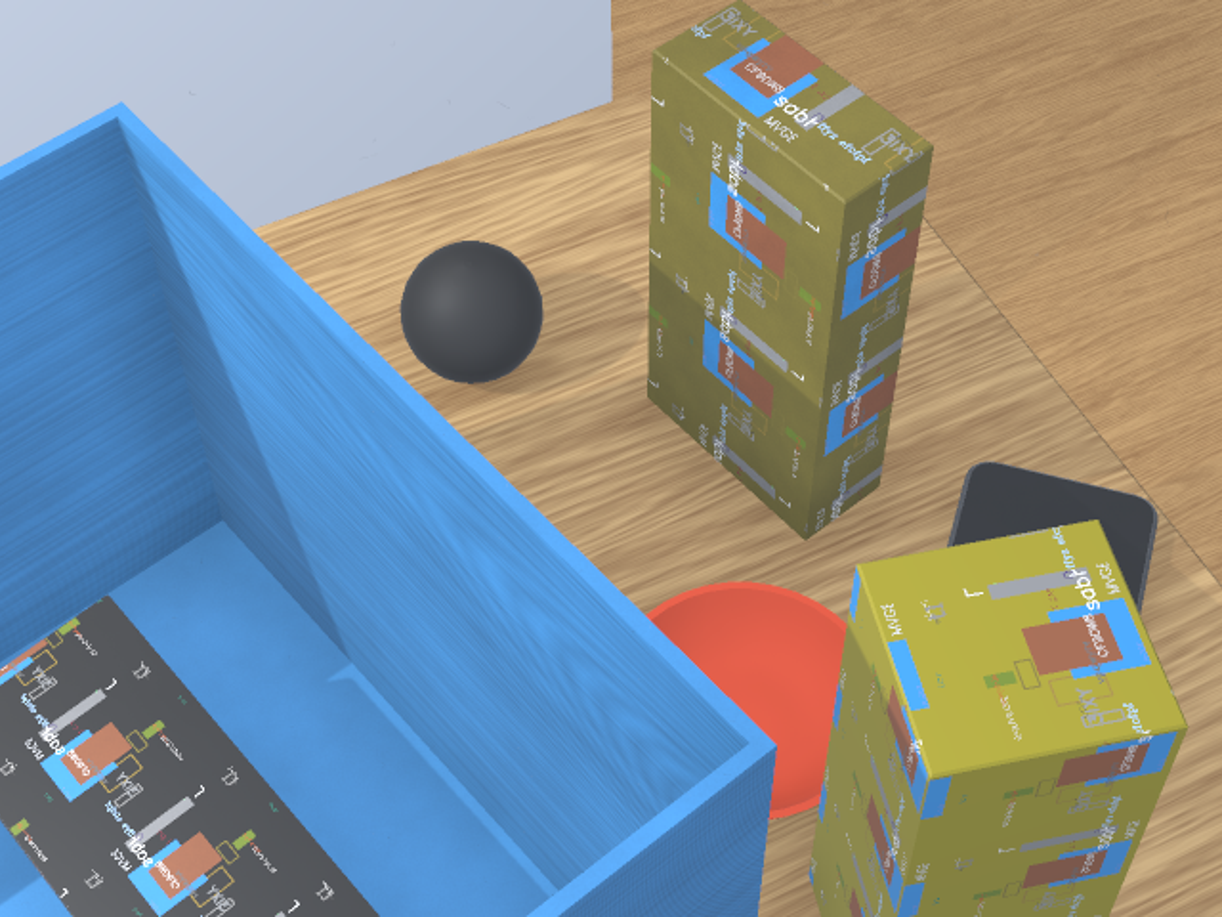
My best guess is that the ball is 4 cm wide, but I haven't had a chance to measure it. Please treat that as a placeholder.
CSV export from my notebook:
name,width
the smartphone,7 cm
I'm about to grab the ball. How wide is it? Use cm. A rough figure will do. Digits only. 6
